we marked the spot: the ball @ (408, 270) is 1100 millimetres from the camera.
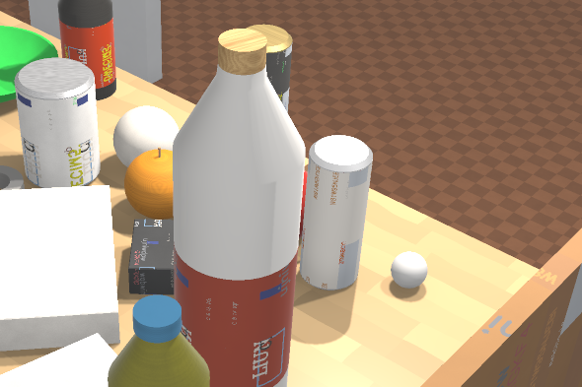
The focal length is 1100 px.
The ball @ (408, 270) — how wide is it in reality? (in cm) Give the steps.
Distance: about 110.0 cm, as given
Edges: (391, 270), (427, 270)
Apparent size = 427 - 391 = 36 px
Physical size = distance * apparent size / focal length = 110.0 * 36 / 1100 = 3.6 cm
